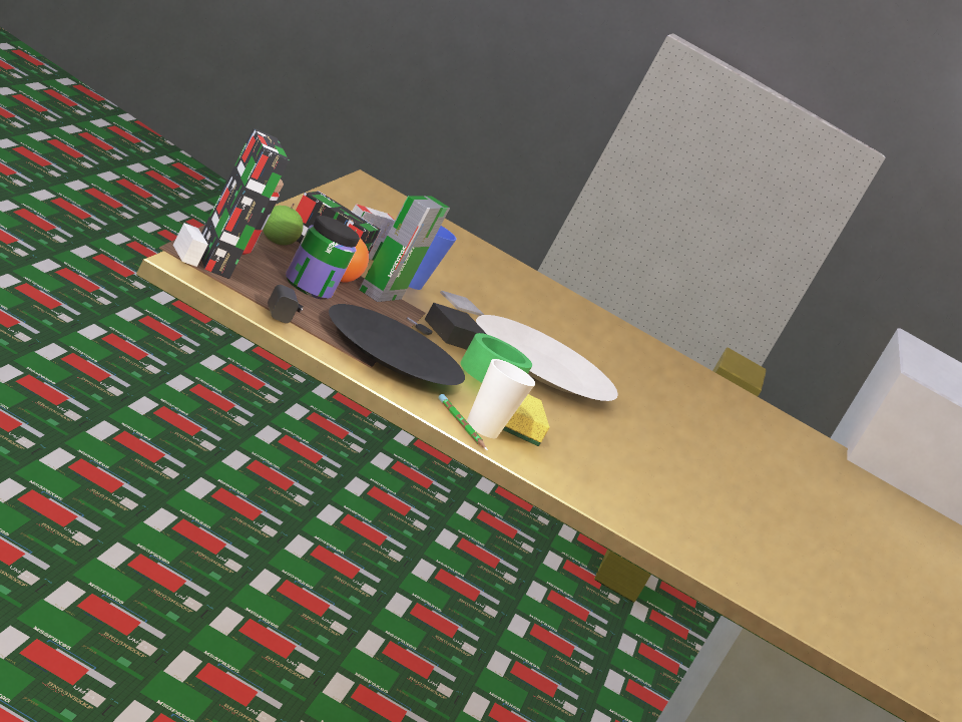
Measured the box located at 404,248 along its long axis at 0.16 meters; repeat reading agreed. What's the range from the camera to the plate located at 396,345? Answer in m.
2.52 meters
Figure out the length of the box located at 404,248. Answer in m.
0.16 meters
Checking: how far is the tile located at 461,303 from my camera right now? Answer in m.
2.87 meters
